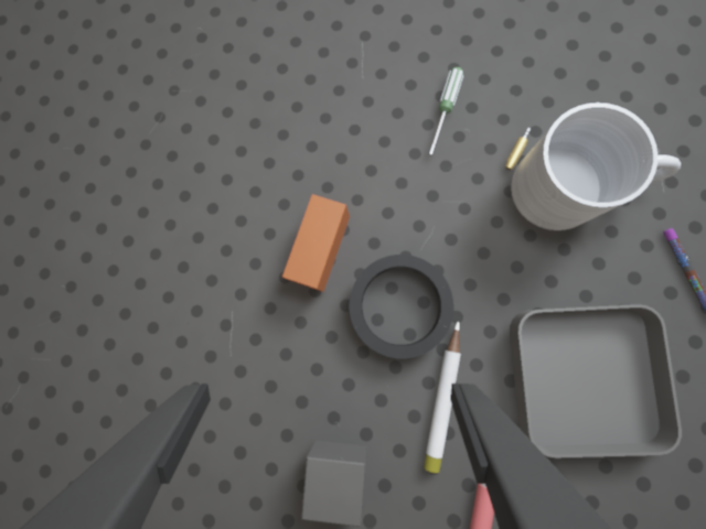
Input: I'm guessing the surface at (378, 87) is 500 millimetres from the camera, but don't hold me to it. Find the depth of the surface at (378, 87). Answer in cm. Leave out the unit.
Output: 43.9
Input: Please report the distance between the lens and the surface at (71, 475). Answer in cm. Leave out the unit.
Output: 40.8
